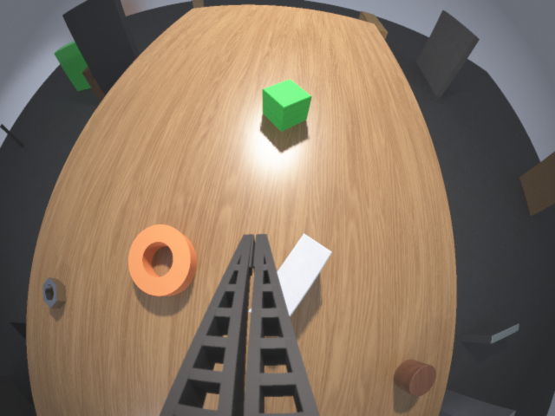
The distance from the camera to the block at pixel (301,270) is 152 millimetres.
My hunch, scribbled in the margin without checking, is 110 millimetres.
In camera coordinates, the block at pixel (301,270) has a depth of 152 millimetres.
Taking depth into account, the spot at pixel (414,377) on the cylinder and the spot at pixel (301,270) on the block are 152 millimetres apart.
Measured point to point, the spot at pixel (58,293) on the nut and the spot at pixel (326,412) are 310 millimetres apart.
